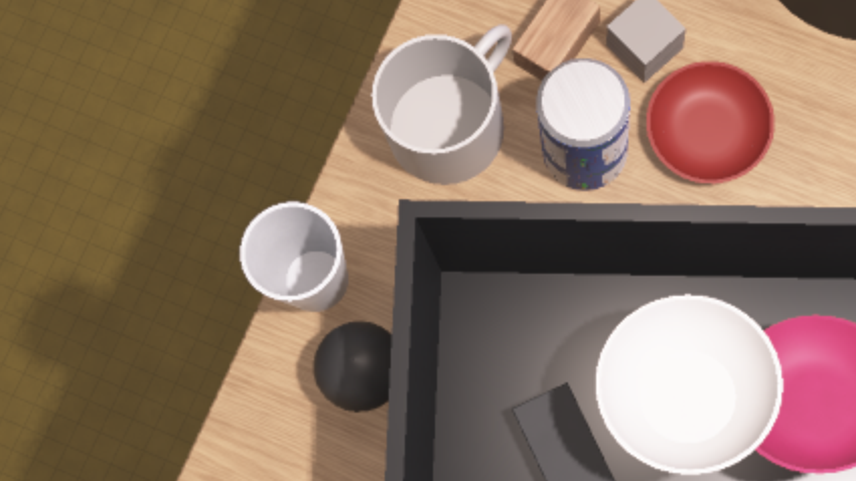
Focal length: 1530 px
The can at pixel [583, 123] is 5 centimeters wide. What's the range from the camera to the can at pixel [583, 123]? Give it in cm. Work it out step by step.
Real span: about 5.0 cm (given)
Endpoints: (538, 124), (627, 124)
Apparent span = 627 - 538 = 89 px
Distance = focal length * real span / apparent span = 1530 * 5.0 / 89 = 86.0 cm
